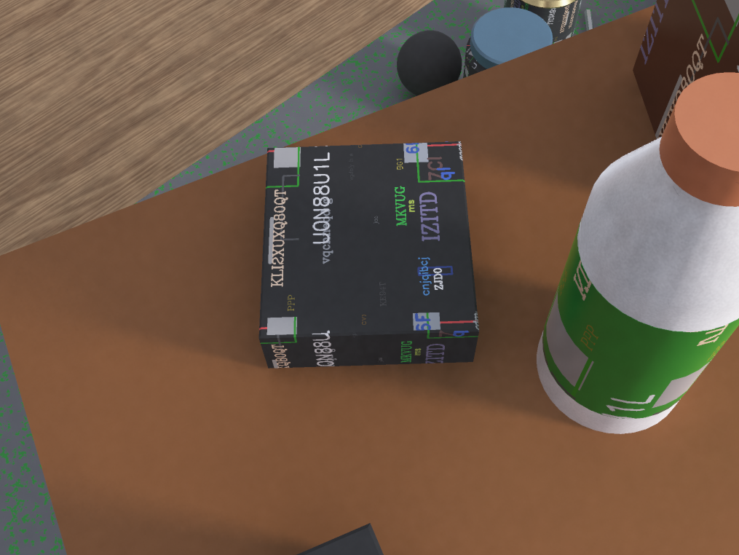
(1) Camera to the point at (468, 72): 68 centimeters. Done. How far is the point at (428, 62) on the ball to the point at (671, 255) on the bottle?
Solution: I get 57.5 centimeters.
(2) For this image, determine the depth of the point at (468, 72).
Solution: 68 centimeters, going by the figure you gave.
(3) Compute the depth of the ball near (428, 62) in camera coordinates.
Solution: That's 73.1 centimeters.
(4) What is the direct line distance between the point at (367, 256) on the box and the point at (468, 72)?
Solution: Straight line: 44.7 centimeters.
